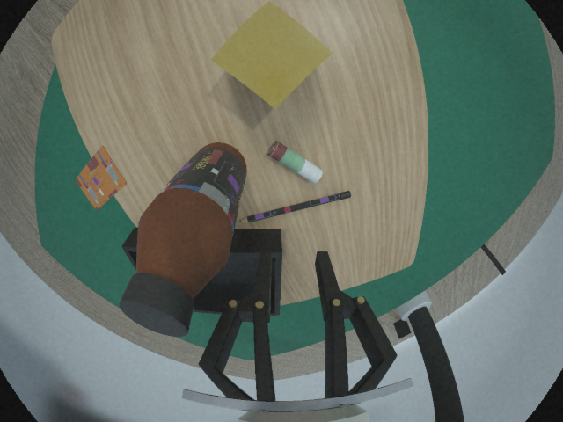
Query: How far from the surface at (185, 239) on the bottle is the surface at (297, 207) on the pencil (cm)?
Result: 13.5 centimetres
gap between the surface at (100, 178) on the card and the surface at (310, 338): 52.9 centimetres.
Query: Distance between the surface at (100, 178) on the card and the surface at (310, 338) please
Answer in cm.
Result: 52.9 centimetres
